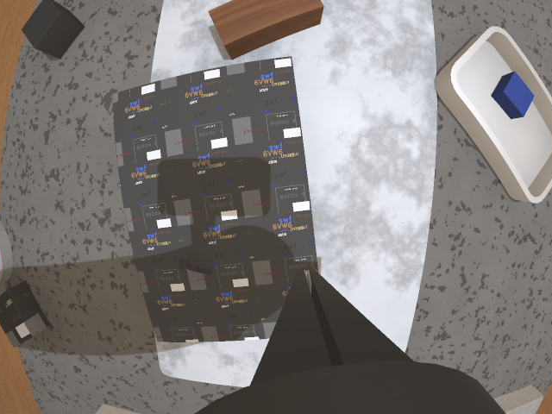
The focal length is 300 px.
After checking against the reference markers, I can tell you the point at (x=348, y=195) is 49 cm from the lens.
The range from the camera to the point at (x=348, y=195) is 49 cm.
